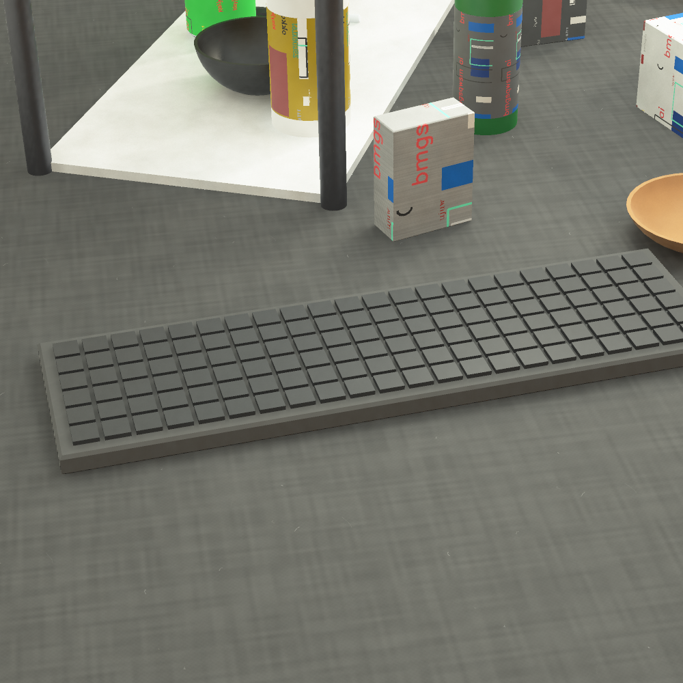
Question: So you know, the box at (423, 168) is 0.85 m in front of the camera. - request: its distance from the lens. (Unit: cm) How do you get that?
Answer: Distance from the camera ≈ 85.0 cm (your figure)
So the depth is 85.0 cm.
